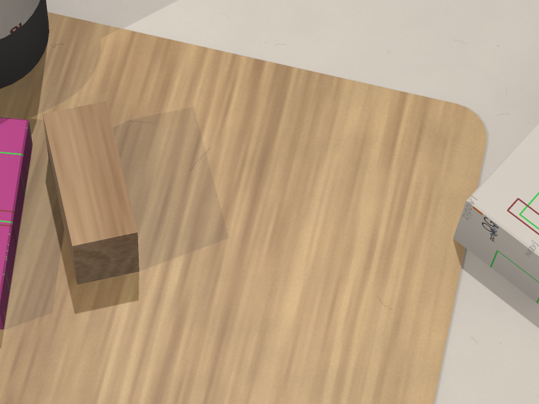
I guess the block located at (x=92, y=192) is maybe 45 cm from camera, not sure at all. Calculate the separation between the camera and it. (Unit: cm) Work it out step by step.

True size ≈ 2.7 cm
Edges: (58, 200), (125, 184)
Size in the image = √((125 − 58)² + (200 − 184)²) = 69 px
Focal length ≈ 1810 px
Depth = focal length × true size / size in the image = 1810 × 2.7 / 69 = 70.8 cm
